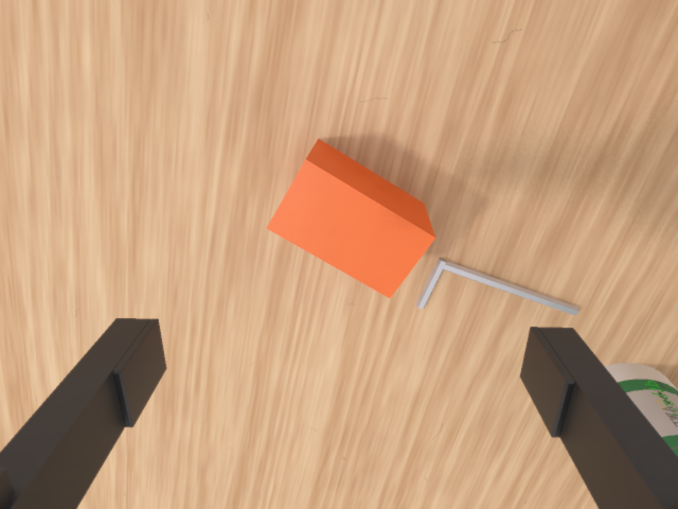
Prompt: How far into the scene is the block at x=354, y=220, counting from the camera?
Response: approximately 202 mm

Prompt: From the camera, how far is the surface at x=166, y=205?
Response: approximately 258 mm

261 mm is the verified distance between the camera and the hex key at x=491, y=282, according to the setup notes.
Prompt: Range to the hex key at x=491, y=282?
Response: 261 mm

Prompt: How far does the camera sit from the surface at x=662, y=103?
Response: approximately 222 mm

